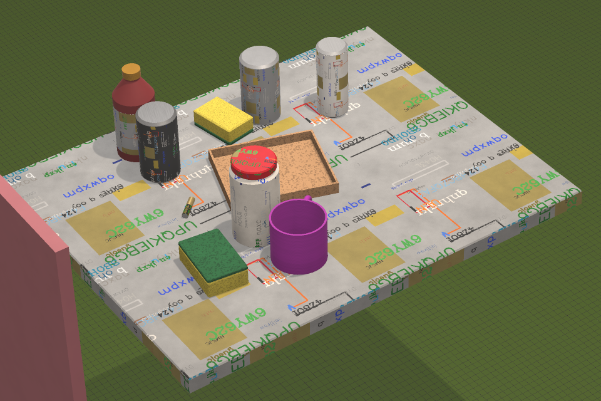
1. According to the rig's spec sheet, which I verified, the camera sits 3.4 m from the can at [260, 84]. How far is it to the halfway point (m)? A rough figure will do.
1.7 m
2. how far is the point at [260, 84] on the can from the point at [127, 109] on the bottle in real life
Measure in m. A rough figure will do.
0.2 m
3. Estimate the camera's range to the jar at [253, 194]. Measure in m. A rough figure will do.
3.1 m
